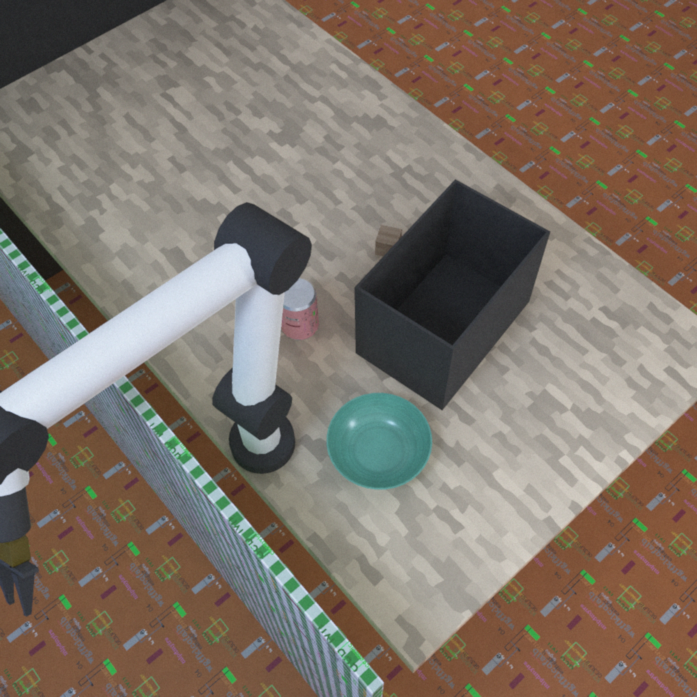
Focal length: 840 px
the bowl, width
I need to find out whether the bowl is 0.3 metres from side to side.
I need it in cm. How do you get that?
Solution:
Depth ≈ 146.2 cm
Edge pixels: (326, 441), (431, 441)
Apparent size = 431 - 326 = 105 px
Actual size = depth × apparent size / focal length = 146.2 × 105 / 840 = 18.3 cm
